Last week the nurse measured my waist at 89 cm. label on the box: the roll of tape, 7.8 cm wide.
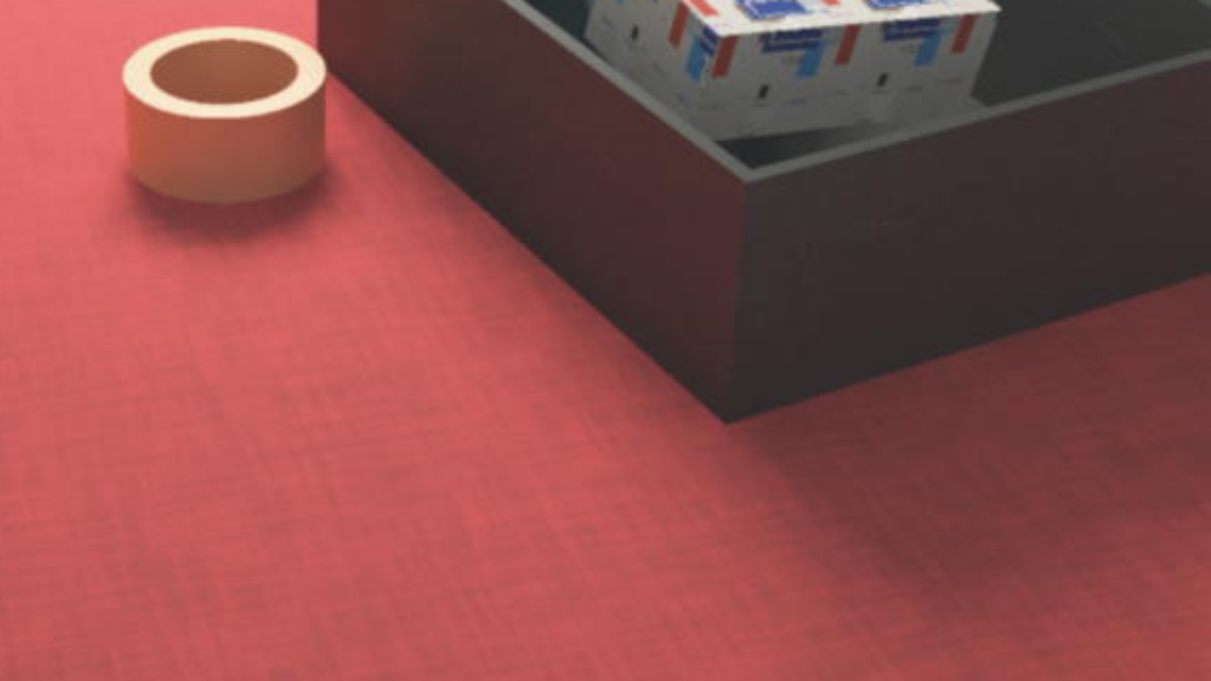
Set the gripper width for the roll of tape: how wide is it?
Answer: 7.8 cm wide.
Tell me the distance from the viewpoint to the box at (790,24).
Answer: 90.3 cm from the camera.
